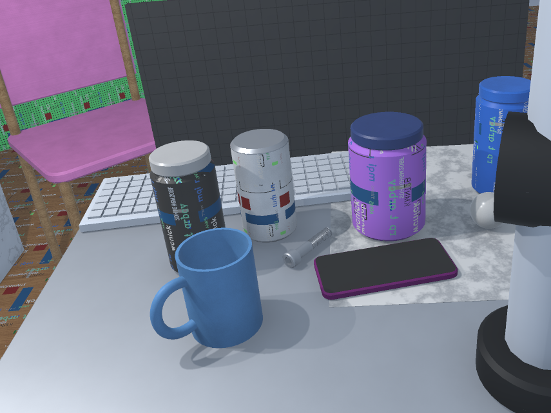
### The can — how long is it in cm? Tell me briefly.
close to 13.2 cm

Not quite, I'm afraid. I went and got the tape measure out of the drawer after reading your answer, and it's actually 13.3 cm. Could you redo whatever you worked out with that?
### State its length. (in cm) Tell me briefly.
It's 13.3 cm.

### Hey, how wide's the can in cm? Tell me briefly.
6.4 cm

